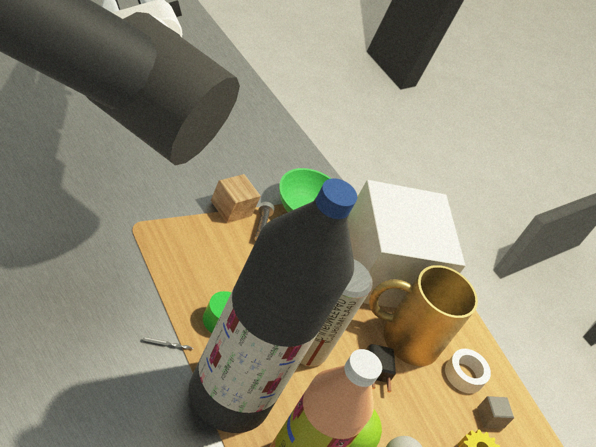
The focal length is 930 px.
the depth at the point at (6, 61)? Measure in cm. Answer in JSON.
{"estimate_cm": 117.3}
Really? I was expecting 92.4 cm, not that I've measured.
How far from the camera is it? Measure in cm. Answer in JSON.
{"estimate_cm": 117.3}
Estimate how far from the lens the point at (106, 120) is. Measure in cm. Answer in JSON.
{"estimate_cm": 116.5}
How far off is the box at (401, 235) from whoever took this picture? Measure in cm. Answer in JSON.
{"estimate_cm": 106.4}
